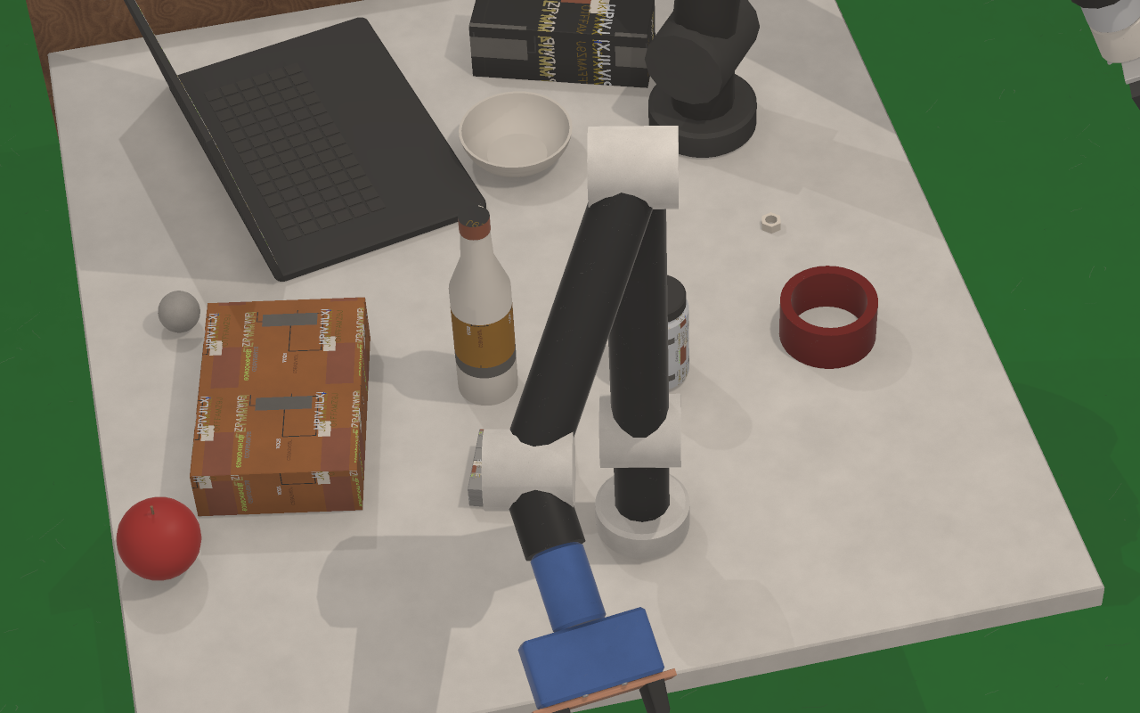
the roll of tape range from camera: 2.63 metres
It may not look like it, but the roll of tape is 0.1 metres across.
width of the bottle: 0.06 metres
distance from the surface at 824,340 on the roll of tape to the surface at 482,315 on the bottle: 0.36 metres
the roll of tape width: 0.1 metres
